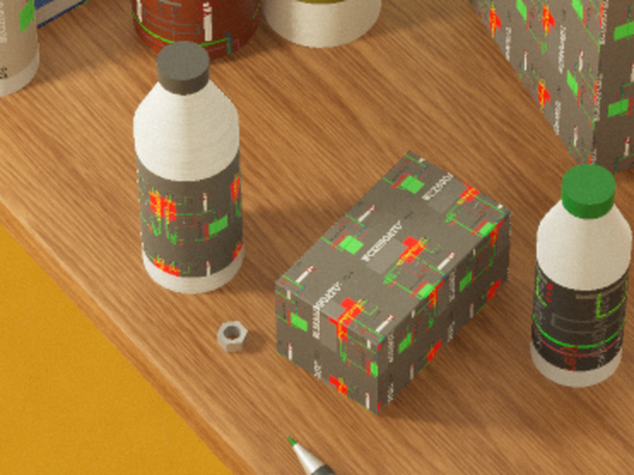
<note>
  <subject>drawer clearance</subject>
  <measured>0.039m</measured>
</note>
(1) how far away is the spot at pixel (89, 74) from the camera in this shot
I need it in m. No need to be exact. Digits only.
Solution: 2.3
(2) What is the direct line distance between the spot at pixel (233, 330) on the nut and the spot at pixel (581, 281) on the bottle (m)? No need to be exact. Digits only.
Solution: 0.2
